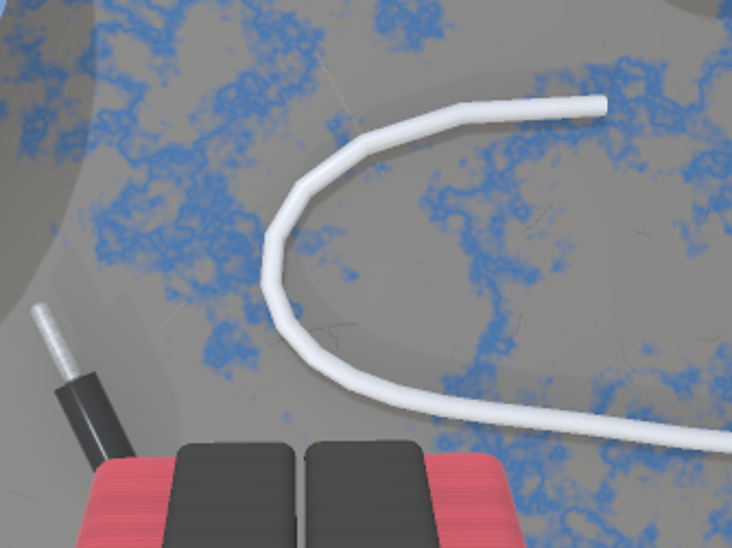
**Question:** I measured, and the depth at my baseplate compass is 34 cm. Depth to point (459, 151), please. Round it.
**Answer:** 27 cm

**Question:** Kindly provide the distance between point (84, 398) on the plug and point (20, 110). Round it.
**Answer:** 6 cm

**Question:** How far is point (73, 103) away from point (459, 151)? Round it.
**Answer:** 9 cm

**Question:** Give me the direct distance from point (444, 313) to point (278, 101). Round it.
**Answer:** 6 cm

